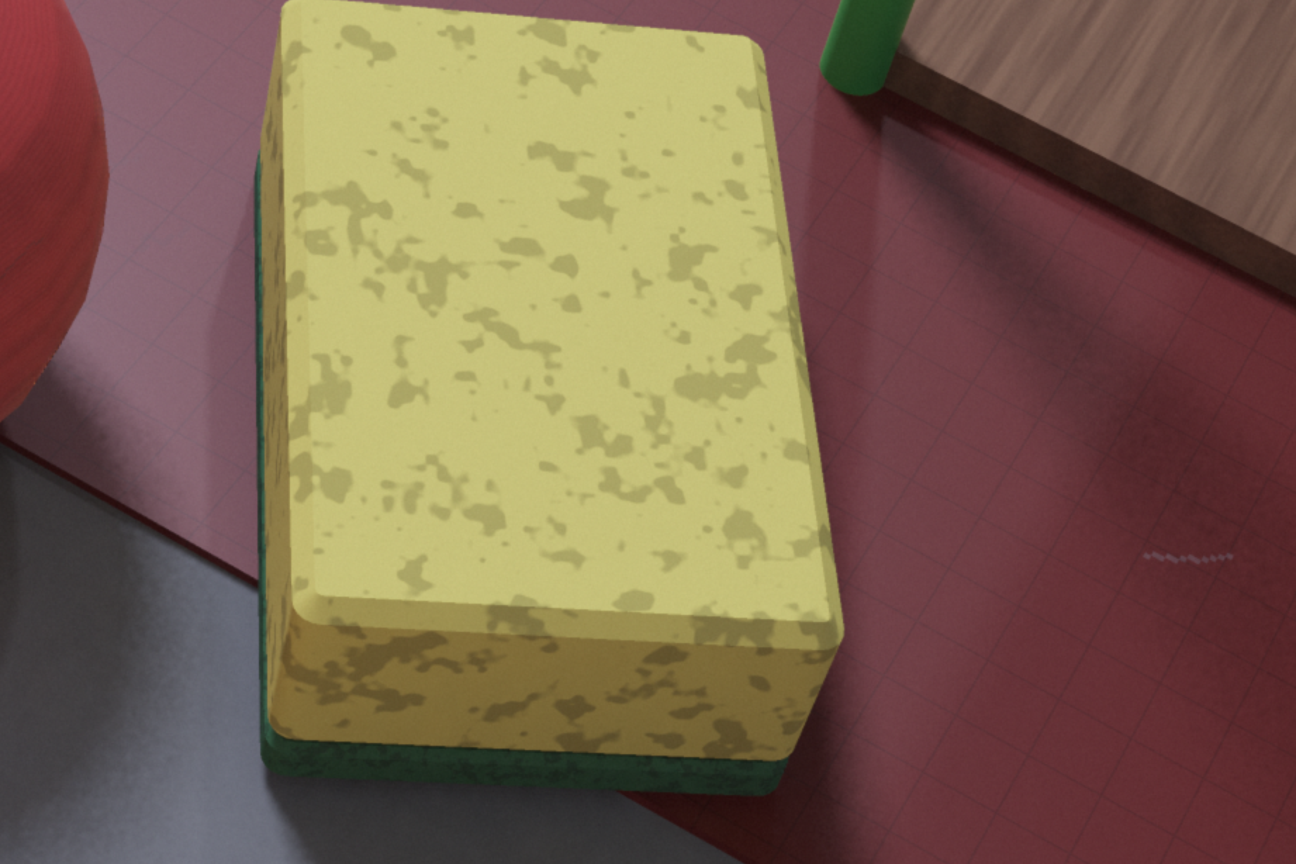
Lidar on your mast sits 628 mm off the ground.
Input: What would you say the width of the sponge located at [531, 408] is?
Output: 60 mm.
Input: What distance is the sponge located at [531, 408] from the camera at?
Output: 337 mm.
